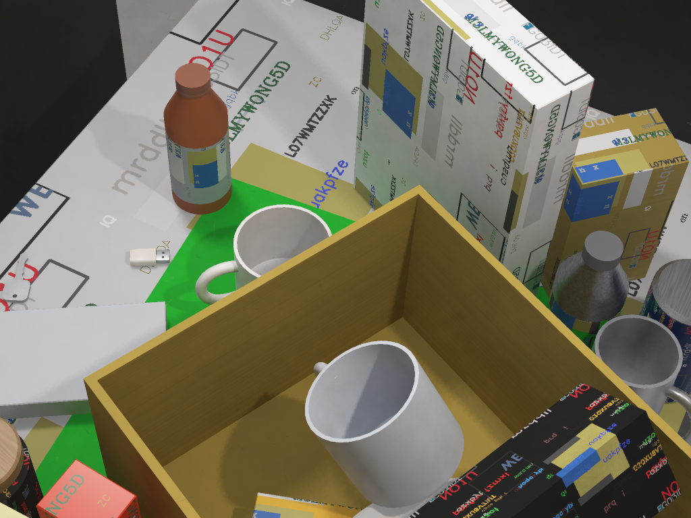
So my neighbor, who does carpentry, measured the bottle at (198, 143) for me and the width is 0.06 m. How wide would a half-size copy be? 0.03 m
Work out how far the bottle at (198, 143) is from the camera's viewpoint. Approx. 1.19 m
